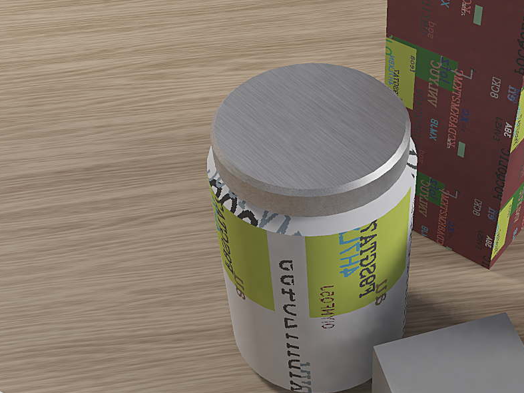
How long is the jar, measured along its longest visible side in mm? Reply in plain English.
The overall length of the jar works out to 154 mm.

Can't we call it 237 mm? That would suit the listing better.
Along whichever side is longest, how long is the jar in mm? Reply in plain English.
The longest visible dimension of the jar is 154 mm.

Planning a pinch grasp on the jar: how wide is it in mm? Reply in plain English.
The jar measures 82 mm across.

